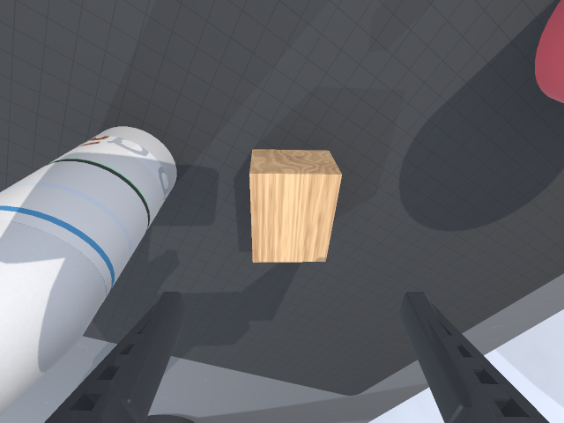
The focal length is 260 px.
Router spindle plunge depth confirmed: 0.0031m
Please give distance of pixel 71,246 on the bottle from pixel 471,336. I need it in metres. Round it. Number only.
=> 0.33
